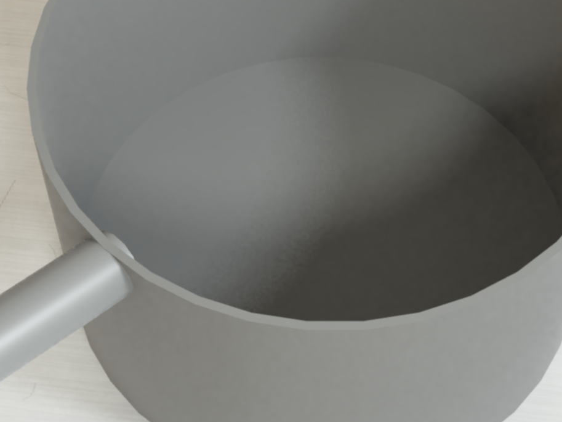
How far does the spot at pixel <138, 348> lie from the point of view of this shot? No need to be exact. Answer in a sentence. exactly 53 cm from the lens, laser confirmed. The range from the camera to the spot at pixel <138, 348> is 53 cm.
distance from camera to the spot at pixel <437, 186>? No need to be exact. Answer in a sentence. The spot at pixel <437, 186> is at a depth of 63 cm.
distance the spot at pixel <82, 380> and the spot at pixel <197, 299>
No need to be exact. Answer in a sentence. From the spot at pixel <82, 380> to the spot at pixel <197, 299> it is 12 cm.
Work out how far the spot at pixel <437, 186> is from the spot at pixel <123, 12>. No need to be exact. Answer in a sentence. Going straight from the spot at pixel <437, 186> to the spot at pixel <123, 12> covers 13 cm.
